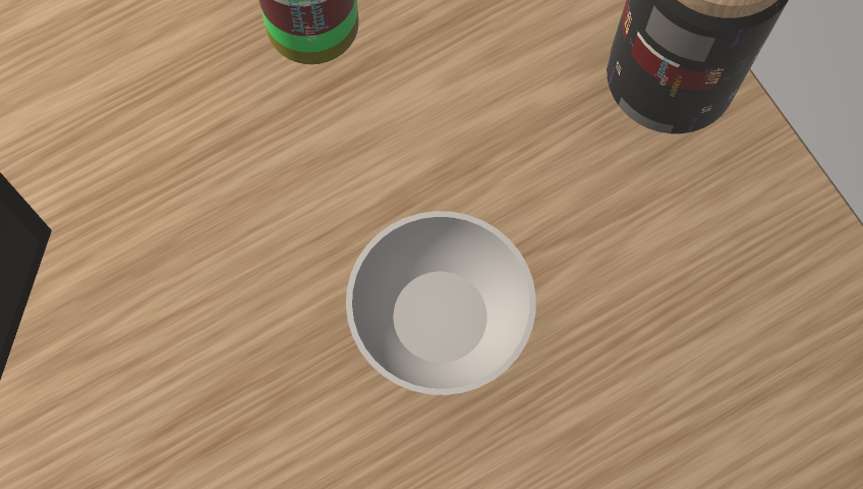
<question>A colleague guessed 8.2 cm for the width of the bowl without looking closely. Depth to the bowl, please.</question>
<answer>64.6 cm.</answer>
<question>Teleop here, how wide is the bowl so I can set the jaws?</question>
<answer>9.1 cm.</answer>
